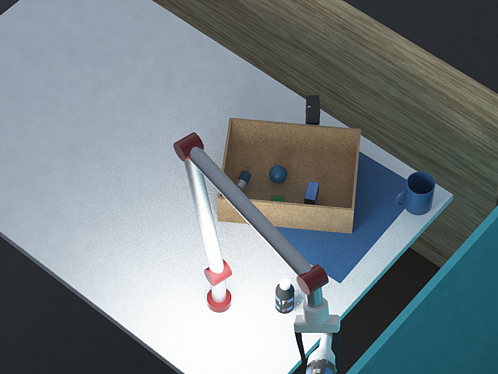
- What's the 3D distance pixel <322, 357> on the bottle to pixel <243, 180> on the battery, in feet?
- 2.8 feet
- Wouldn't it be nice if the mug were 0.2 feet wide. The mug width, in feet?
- 0.3 feet
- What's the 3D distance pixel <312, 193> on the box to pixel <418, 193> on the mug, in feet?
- 1.1 feet
